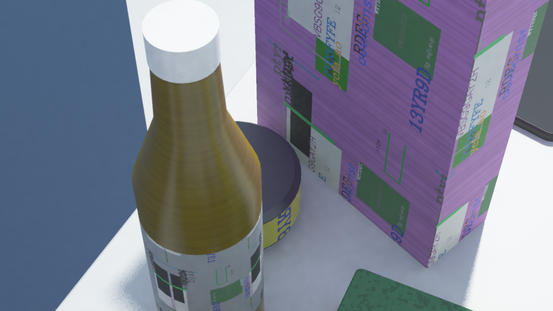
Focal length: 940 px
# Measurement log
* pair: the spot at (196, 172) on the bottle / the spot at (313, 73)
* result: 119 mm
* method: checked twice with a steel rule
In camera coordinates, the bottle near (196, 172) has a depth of 297 mm.
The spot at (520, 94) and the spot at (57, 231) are 564 mm apart.
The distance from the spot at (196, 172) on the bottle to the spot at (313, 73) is 119 mm.
